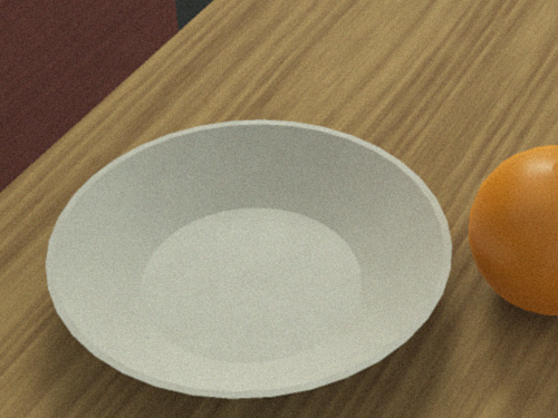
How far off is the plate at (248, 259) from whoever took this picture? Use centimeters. 49.7 centimetres
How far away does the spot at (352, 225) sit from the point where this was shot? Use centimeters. 50.6 centimetres
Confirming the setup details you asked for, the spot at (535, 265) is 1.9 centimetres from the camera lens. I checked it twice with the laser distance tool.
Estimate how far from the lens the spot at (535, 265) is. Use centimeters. Roughly 44 centimetres. The 1.9 centimetres figure must have the wrong number or unit.
